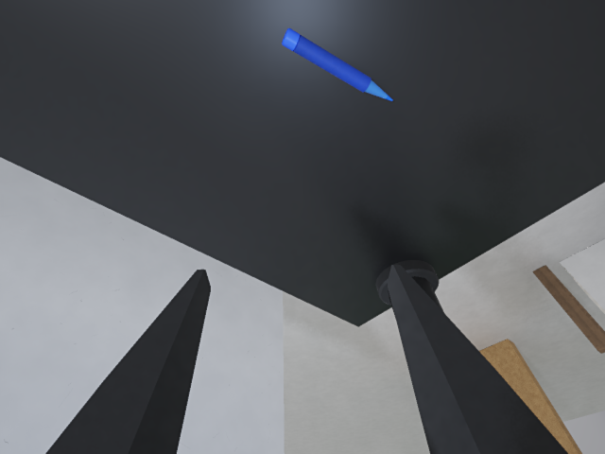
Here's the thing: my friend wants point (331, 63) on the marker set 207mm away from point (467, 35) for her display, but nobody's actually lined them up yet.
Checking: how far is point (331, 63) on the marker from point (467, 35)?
118mm
